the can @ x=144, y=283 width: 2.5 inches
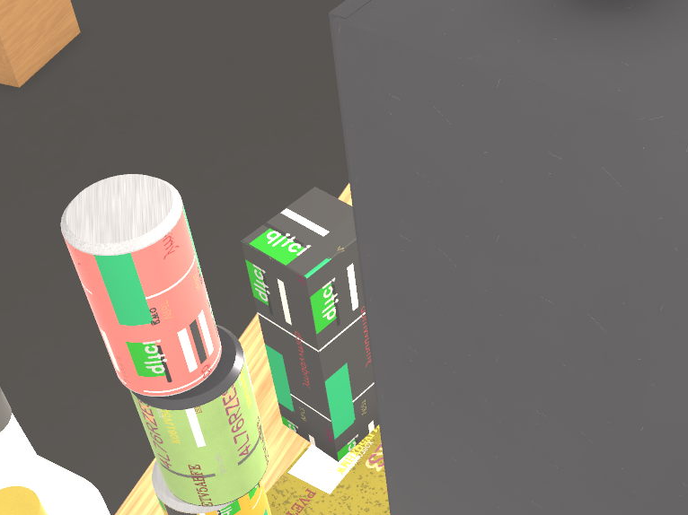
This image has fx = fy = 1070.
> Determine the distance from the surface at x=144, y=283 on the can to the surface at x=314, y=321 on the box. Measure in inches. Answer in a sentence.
The 3D distance between the surface at x=144, y=283 on the can and the surface at x=314, y=321 on the box comes to 8 inches.
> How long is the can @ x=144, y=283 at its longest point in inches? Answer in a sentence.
The span of the can @ x=144, y=283 along its longest direction is 5.2 inches.
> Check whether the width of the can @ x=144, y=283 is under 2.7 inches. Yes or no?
Yes.
